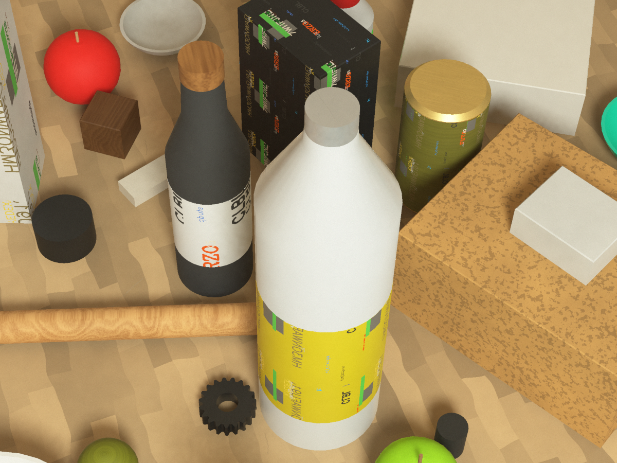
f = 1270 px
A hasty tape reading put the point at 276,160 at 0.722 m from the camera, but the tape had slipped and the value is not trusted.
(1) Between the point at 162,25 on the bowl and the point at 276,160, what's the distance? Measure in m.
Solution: 0.466
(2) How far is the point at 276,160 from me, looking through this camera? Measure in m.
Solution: 0.736
